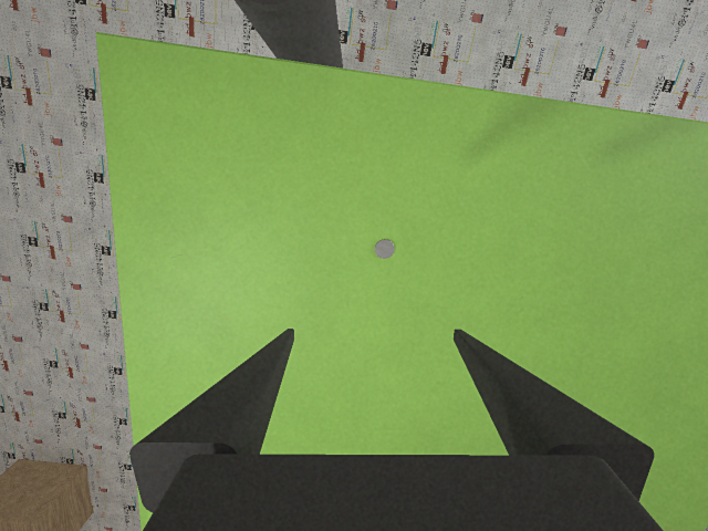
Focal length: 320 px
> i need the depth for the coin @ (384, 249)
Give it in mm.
320 millimeters
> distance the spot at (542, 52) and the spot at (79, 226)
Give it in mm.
1458 millimeters
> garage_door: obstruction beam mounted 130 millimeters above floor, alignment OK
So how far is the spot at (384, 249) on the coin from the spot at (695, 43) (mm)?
1199 millimeters
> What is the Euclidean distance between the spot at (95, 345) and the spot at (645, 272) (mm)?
1489 millimeters
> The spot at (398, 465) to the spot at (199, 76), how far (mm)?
322 millimeters
